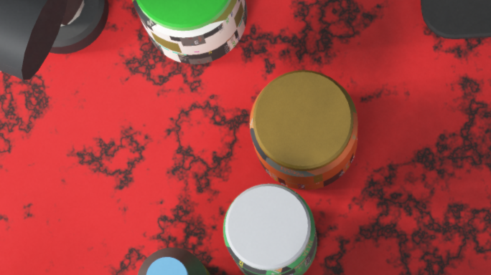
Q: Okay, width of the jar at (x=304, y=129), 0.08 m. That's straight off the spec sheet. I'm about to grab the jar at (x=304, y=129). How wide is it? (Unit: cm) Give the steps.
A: Real size ~ 8.0 cm (from the question)
No estimate is needed, so the answer is 8.0 cm.
